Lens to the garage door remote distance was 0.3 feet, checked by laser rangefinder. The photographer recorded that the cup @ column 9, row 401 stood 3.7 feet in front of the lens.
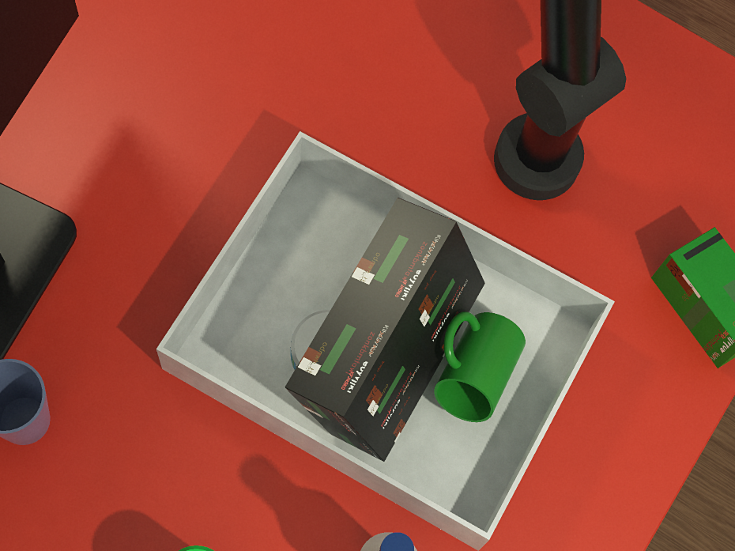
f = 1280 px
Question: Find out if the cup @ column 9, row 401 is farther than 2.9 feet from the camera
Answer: Yes

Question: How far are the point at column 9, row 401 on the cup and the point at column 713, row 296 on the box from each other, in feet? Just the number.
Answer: 2.1

